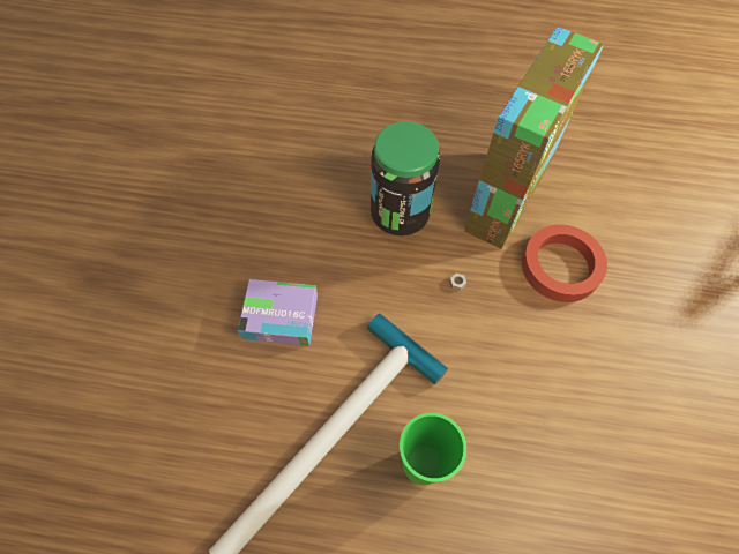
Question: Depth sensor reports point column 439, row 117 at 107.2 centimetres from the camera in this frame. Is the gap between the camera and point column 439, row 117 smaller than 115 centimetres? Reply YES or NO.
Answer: YES.

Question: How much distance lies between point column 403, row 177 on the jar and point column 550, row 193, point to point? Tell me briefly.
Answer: I get 33 centimetres.

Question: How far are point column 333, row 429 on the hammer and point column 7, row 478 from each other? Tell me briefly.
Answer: Straight line: 45.2 centimetres.

